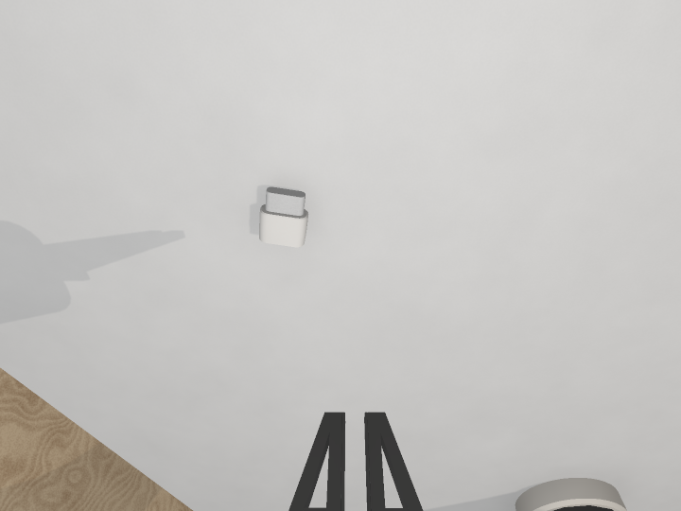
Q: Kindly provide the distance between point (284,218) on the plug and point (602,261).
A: Approx. 174 mm
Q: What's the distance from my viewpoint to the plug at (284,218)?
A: Approx. 208 mm
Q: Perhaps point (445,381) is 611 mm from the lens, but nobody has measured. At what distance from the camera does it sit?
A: Approx. 294 mm
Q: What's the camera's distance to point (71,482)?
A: Approx. 576 mm
